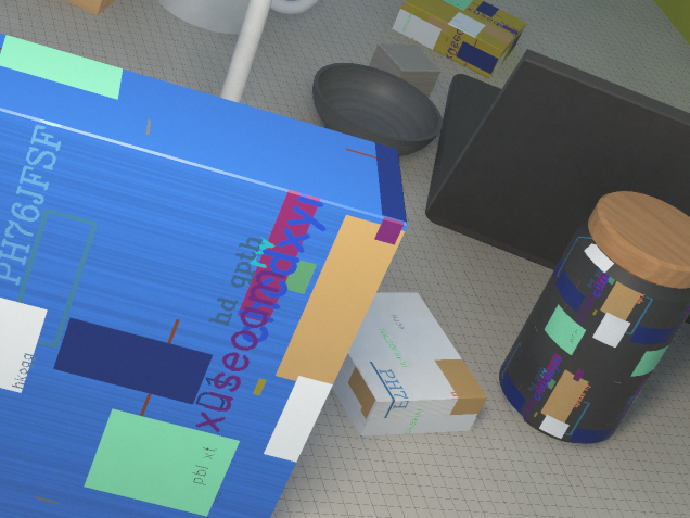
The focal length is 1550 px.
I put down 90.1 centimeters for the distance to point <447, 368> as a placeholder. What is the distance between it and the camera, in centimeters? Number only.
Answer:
85.9
